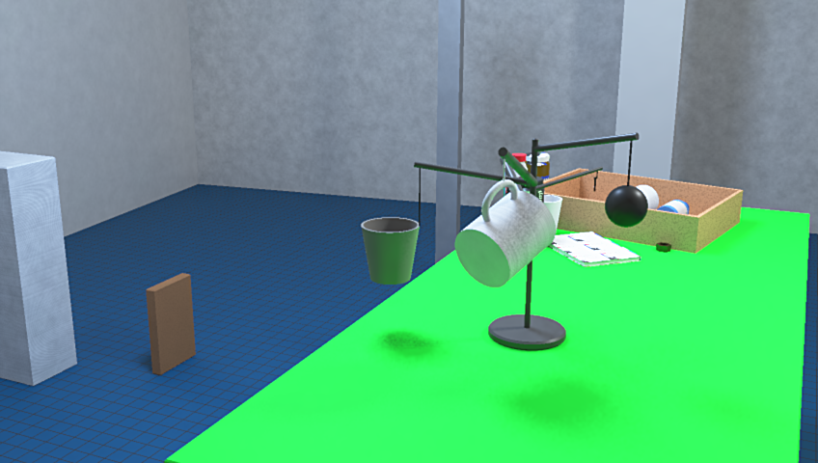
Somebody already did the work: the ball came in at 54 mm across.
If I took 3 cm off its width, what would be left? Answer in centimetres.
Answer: 2.4 cm
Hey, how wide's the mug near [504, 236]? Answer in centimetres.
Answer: 8.9 cm
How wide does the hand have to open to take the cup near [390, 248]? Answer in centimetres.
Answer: 7.1 cm
